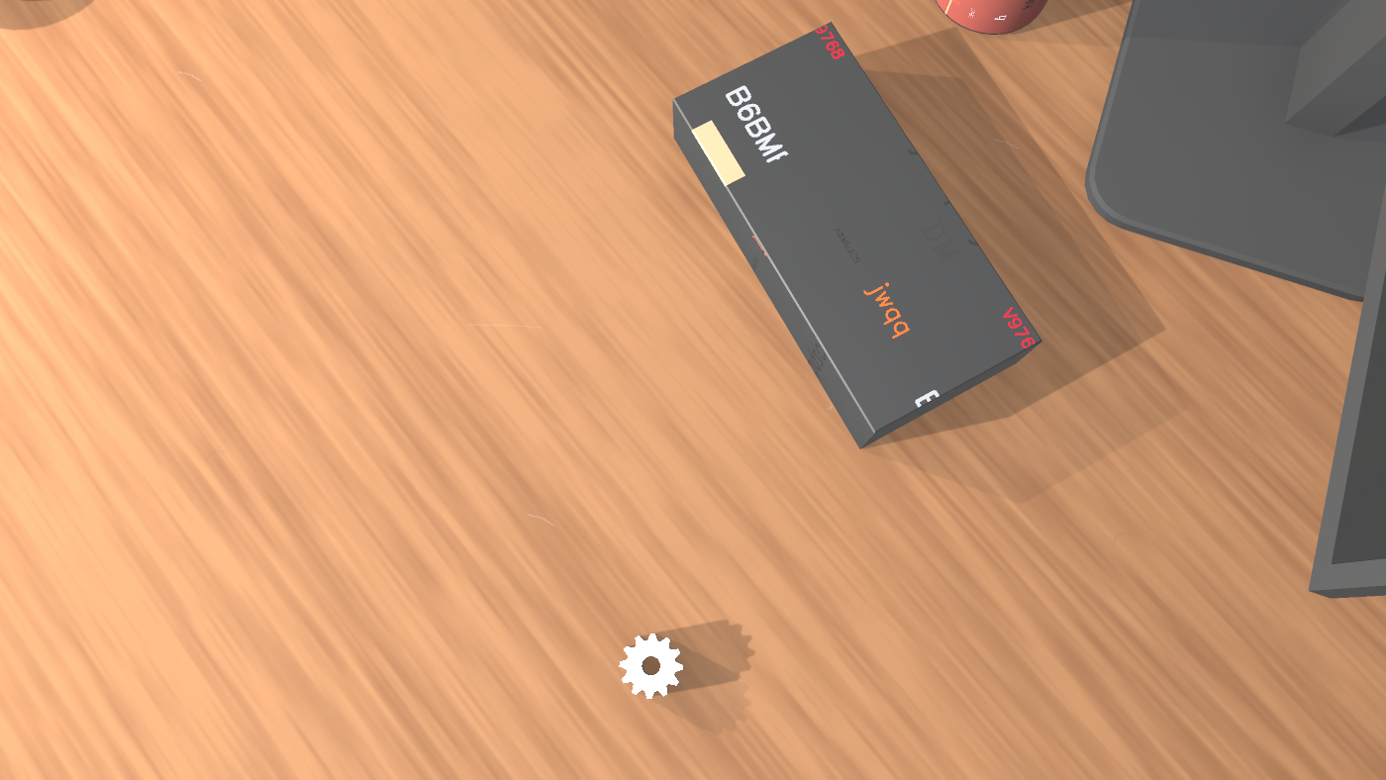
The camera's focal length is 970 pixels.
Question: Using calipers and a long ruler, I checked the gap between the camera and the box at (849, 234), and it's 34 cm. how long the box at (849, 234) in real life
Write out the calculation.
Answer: Depth = 34.0 cm (given)
Opposite edges: (751, 61), (952, 397)
Size in the image = sqrt((952 - 751)^2 + (397 - 61)^2) = 392 px
Physical size = depth * size in the image / focal length = 34.0 * 392 / 970 = 13.7 cm
